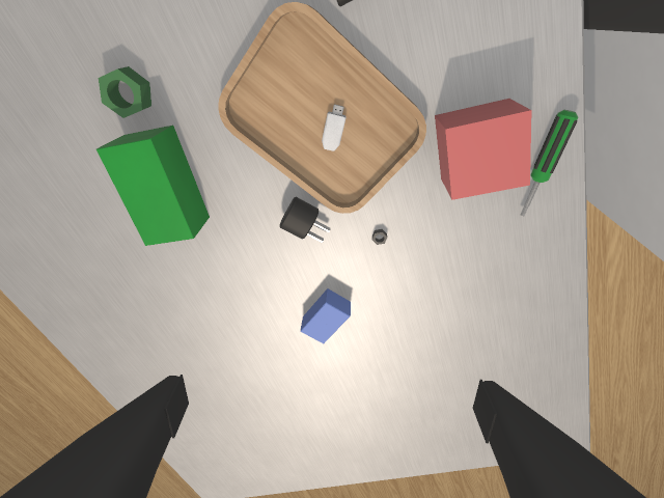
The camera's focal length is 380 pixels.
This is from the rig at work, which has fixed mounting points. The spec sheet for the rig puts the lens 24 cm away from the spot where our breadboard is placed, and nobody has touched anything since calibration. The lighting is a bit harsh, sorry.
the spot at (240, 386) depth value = 50 cm.
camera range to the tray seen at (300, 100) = 30.8 cm.
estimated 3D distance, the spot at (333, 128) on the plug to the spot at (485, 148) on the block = 11.7 cm.
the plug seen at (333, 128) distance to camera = 31.1 cm.
